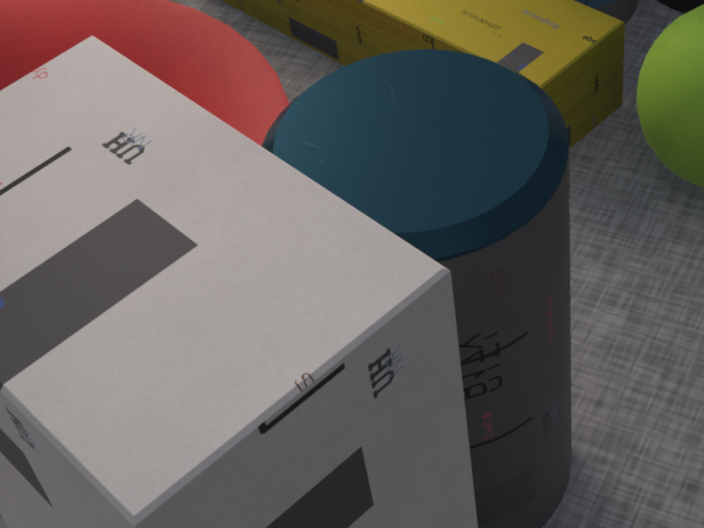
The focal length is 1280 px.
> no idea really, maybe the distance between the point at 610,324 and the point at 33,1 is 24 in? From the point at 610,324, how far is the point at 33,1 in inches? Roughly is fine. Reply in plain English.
The Euclidean distance from the point at 610,324 to the point at 33,1 measures 11 in.
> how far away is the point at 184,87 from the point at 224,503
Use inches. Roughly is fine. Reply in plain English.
The distance from the point at 224,503 to the point at 184,87 is 12 in.
